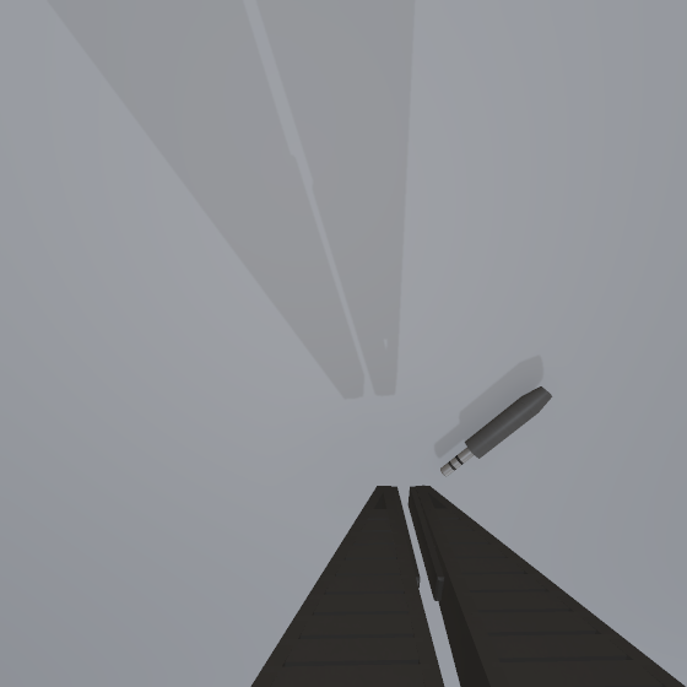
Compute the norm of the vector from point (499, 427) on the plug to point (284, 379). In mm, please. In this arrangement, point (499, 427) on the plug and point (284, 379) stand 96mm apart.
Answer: 96mm
